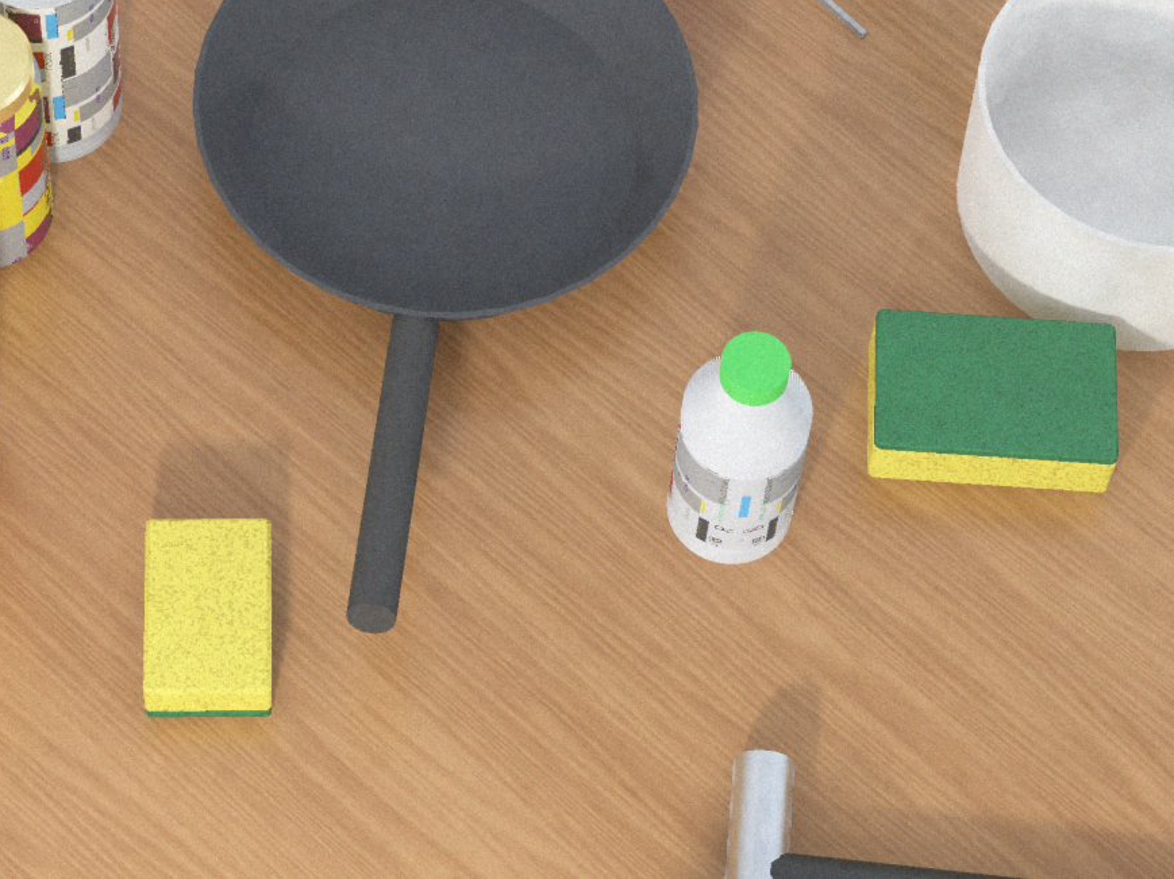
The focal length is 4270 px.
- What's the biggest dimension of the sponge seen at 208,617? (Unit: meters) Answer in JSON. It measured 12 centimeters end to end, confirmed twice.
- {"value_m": 0.12}
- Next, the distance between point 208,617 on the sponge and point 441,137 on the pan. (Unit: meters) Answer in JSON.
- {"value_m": 0.39}
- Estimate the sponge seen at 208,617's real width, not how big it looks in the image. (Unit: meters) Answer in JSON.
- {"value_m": 0.07}
